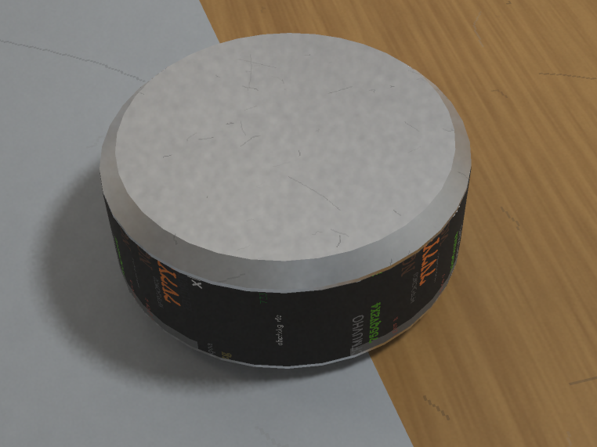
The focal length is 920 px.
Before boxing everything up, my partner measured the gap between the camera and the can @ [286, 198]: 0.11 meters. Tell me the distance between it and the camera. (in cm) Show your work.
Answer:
Distance = 11.0 cm, as given
So the depth is 11.0 cm.
